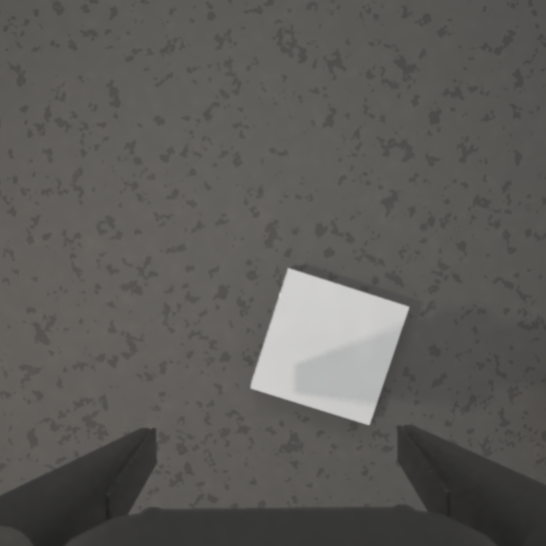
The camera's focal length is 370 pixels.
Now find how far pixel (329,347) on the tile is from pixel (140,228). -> 0.095 m or so.
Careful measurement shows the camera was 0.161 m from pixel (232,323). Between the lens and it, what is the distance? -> 0.161 m, going by the figure you gave.
